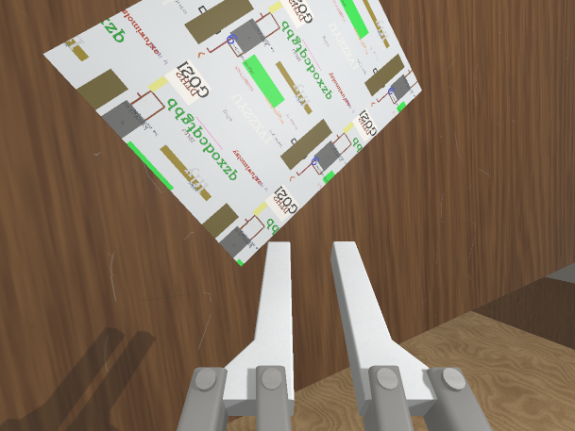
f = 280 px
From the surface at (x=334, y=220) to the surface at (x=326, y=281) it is 0.066 meters.
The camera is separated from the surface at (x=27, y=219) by 0.185 meters.
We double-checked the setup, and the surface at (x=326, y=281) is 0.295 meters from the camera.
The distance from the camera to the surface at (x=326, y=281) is 0.295 meters.
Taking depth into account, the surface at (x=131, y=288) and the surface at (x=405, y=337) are 0.32 meters apart.
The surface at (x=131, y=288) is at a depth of 0.215 meters.
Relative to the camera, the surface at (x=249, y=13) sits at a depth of 0.238 meters.
